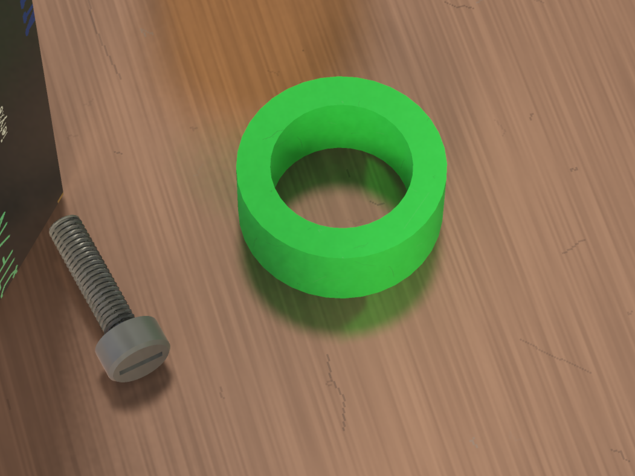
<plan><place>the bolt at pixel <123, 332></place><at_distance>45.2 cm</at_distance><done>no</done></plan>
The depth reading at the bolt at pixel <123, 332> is 56.8 cm.
